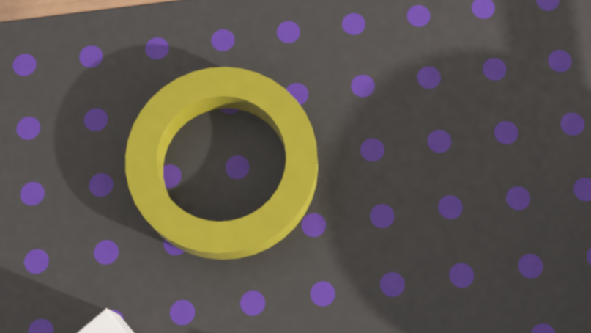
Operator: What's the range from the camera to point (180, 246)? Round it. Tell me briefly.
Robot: Maybe 59 cm.
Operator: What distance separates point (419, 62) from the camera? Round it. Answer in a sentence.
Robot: That's 64 cm.
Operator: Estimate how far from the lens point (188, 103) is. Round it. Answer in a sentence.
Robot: The depth is 61 cm.
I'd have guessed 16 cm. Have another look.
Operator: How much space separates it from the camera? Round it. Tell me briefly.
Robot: Looks like 61 cm.
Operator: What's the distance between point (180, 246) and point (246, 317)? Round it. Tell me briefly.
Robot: Roughly 6 cm in a straight line.
